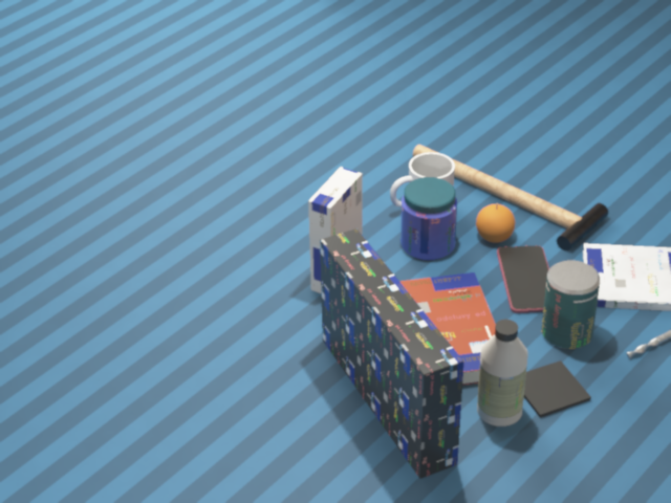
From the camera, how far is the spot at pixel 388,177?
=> 234 centimetres.
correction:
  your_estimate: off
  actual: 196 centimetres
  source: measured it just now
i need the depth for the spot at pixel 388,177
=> 196 centimetres.
